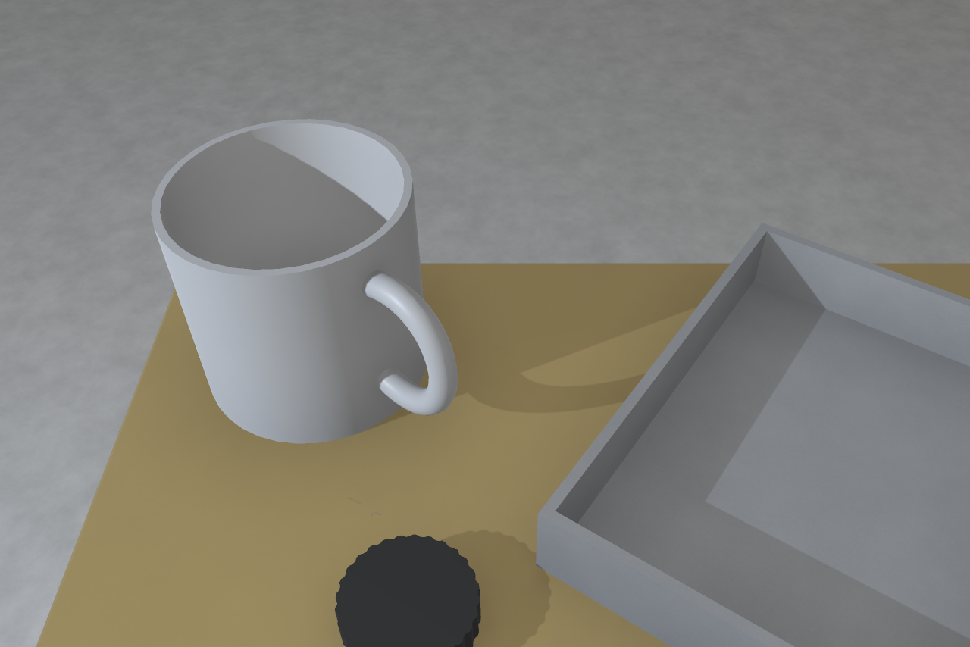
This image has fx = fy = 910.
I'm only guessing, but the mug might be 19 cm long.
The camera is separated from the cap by 28.8 cm.
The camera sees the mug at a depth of 30.3 cm.
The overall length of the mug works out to 12.4 cm.
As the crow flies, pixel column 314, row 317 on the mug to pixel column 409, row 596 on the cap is 9.5 cm.
